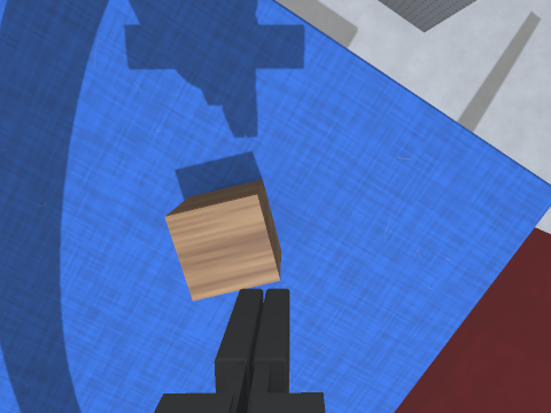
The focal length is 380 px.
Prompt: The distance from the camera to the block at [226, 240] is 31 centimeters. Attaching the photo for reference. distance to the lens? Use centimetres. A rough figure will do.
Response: 31 centimeters.

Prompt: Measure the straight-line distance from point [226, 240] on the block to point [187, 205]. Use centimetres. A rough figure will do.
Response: 5 centimeters.

